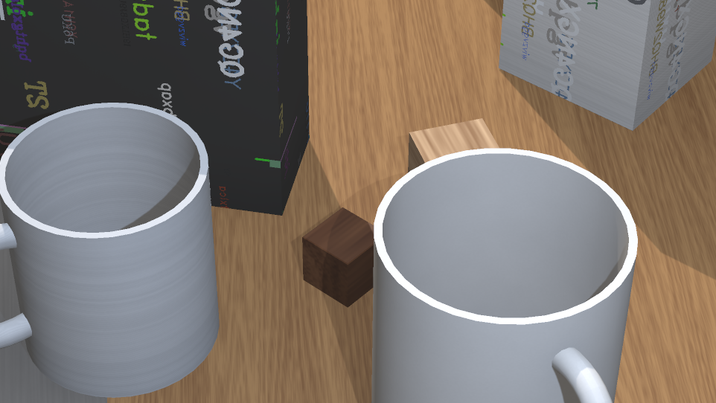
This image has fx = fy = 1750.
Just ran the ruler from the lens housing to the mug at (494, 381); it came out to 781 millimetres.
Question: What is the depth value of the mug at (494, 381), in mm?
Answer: 781

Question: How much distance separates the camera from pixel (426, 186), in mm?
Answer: 842

